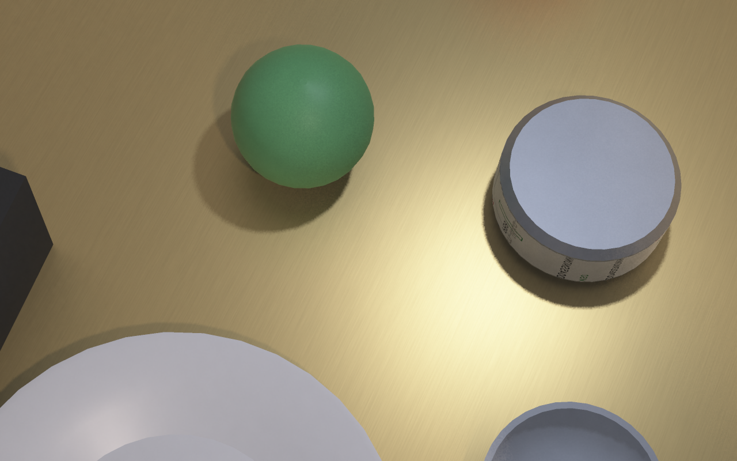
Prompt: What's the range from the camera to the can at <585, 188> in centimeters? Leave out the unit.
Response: 64.7

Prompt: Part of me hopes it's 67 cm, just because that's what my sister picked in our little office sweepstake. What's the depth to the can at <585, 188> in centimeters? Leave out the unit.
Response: 64.7

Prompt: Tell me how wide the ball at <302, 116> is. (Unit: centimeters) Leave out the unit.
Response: 6.5

